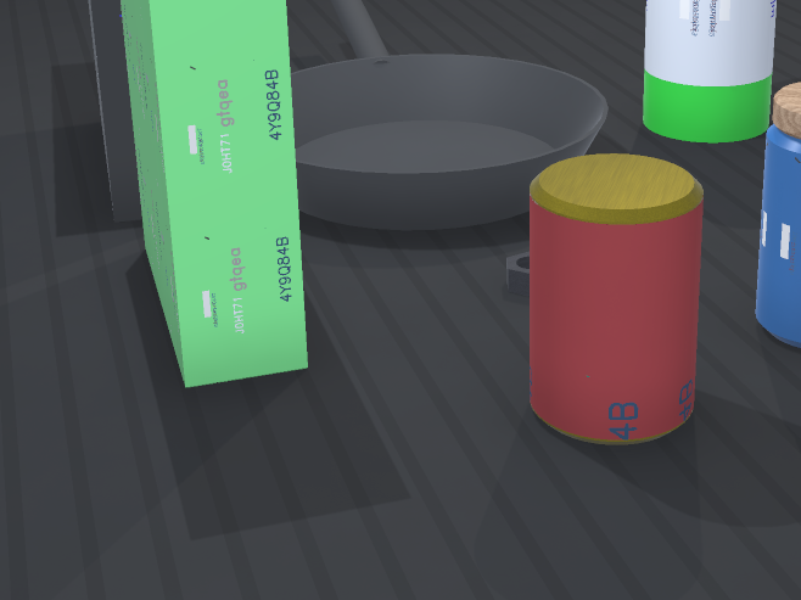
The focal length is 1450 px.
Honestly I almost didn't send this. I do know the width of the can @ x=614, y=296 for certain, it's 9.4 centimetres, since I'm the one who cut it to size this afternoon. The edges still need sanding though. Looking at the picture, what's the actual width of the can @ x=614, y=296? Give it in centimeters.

9.4 centimetres

